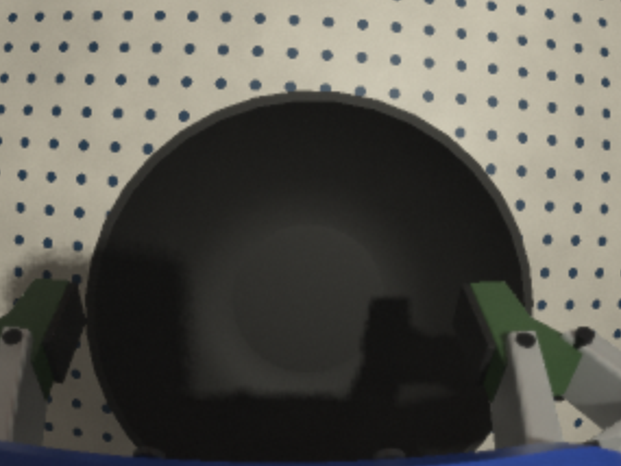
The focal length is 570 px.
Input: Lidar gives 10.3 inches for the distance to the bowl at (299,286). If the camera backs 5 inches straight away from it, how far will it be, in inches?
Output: 15.3 inches
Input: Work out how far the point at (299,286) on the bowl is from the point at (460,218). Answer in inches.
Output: Approximately 3.1 inches
